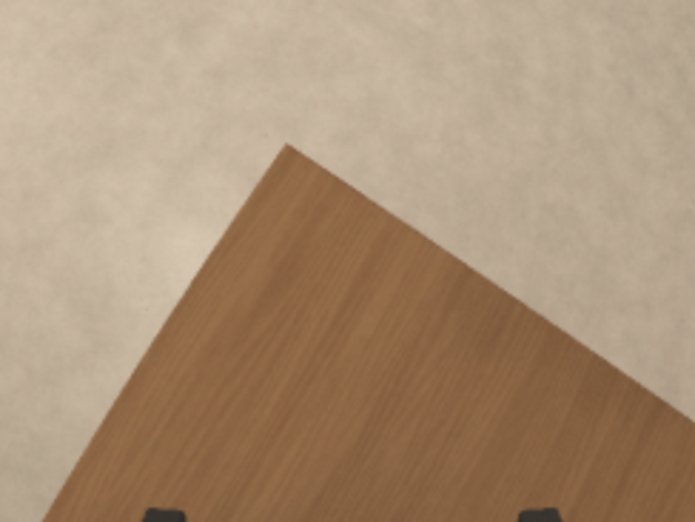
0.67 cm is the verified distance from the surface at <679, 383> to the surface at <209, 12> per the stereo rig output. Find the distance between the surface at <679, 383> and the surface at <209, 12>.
About 120.9 cm, going by the photo. Is 0.67 cm a typo?
